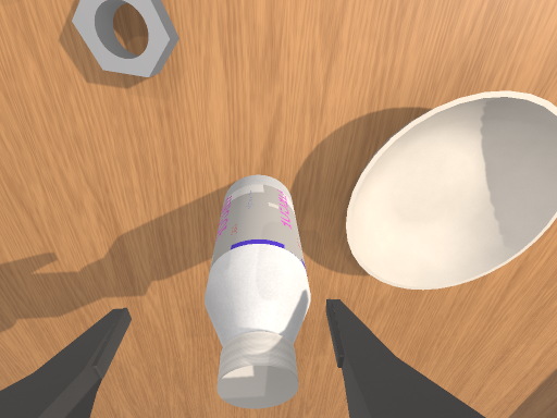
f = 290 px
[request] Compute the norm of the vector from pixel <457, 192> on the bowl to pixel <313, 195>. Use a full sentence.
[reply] As the crow flies, pixel <457, 192> on the bowl to pixel <313, 195> is 10.8 centimetres.
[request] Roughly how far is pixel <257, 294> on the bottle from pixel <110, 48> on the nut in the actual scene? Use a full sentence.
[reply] Going straight from pixel <257, 294> on the bottle to pixel <110, 48> on the nut covers 14.1 centimetres.
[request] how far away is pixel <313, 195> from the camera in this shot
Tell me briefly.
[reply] The z-distance from the camera to pixel <313, 195> is 21.6 centimetres.
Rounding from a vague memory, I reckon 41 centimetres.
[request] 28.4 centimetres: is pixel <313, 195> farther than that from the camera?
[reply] no
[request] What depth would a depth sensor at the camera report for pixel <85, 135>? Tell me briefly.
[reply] The scene depth at pixel <85, 135> is 18.3 centimetres.
